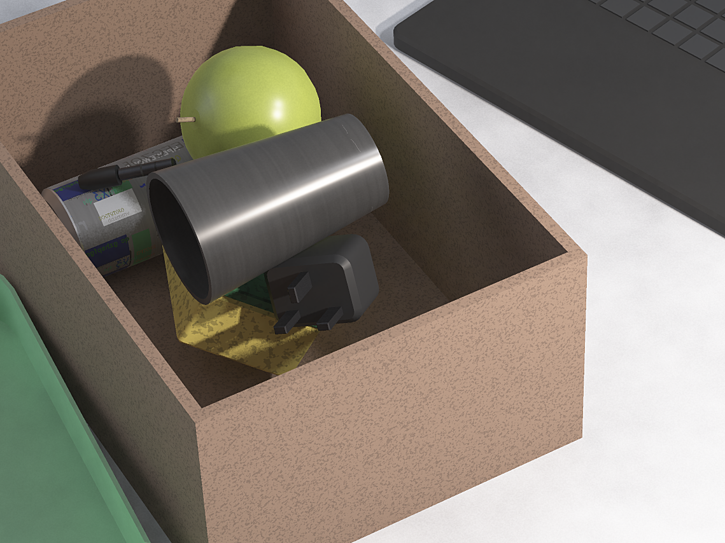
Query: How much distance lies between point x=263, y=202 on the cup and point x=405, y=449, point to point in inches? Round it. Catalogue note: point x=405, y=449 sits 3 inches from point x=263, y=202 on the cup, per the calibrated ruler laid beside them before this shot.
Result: 3
